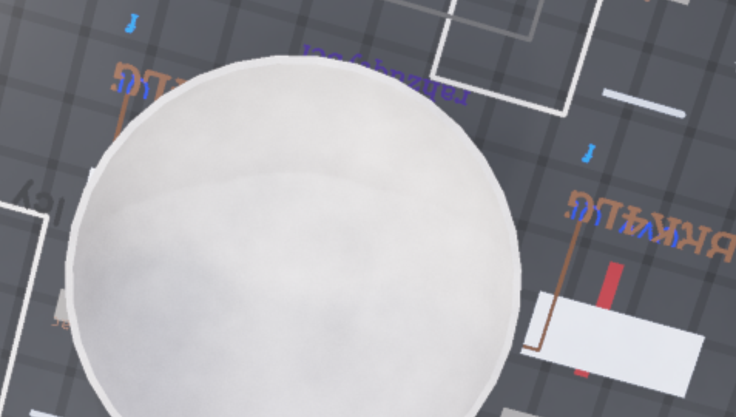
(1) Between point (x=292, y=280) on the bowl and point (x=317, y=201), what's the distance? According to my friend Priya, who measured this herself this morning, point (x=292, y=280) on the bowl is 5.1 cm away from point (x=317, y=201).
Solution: 5.1 cm
